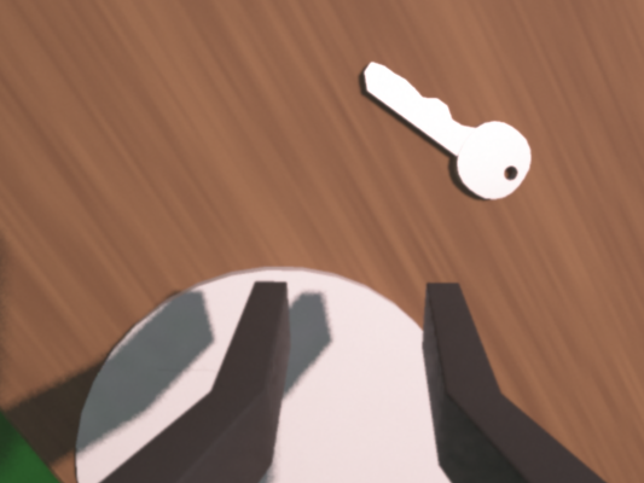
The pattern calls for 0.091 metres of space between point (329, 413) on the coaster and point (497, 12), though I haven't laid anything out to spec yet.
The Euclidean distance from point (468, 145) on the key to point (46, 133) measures 0.101 metres.
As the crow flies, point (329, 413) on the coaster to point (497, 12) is 0.112 metres.
